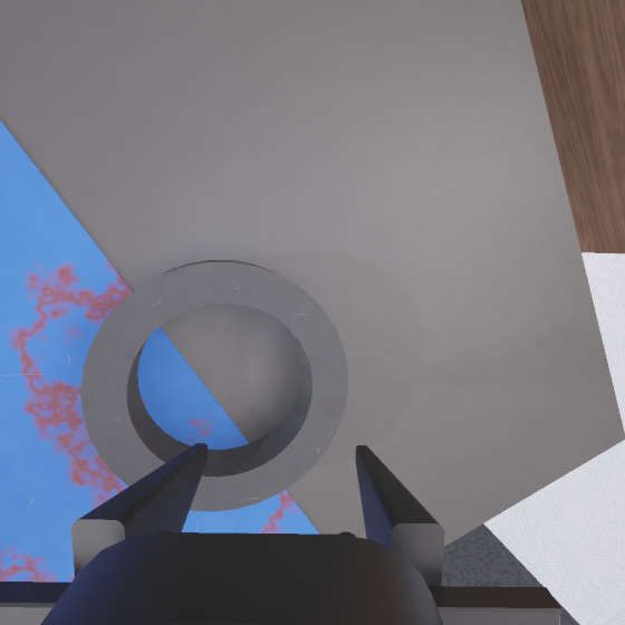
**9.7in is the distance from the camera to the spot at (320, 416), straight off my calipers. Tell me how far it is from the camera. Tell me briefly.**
The distance between the lens and the spot at (320, 416) is 9.7in.

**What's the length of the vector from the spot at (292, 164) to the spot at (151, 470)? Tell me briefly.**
The 3D distance between the spot at (292, 164) and the spot at (151, 470) comes to 7.8in.

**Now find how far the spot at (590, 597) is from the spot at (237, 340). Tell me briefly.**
Measured in 3D, the distance from the spot at (237, 340) to the spot at (590, 597) is 112.5in.

